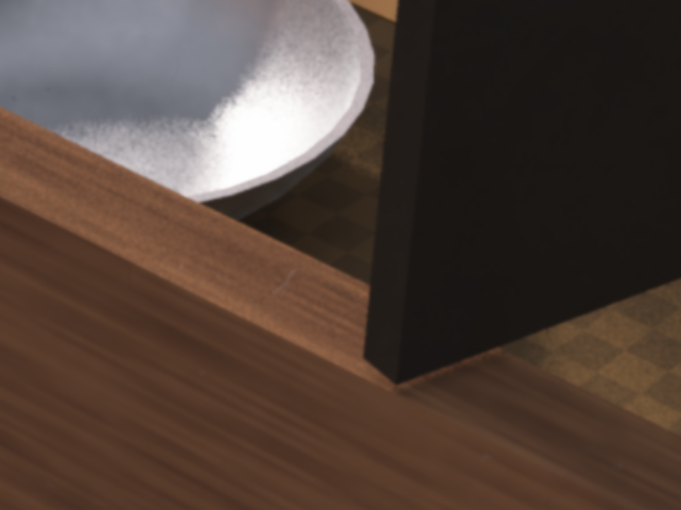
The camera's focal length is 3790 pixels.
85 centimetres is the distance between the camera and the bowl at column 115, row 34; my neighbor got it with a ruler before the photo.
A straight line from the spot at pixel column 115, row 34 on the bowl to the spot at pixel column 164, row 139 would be 4 centimetres long.
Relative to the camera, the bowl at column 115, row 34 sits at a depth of 85 centimetres.
